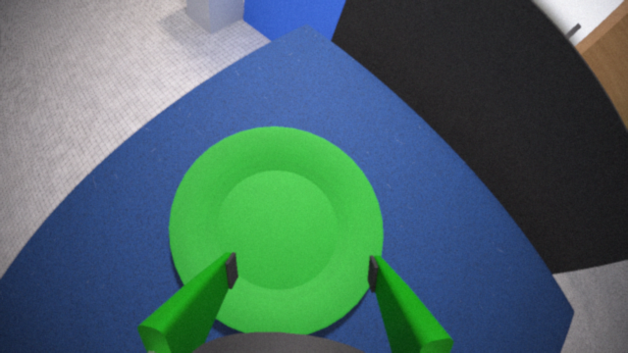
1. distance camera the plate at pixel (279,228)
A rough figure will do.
0.28 m.
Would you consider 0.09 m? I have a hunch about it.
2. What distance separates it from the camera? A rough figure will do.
0.28 m.
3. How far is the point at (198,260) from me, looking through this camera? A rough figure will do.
0.24 m.
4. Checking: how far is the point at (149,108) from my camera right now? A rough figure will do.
1.03 m.
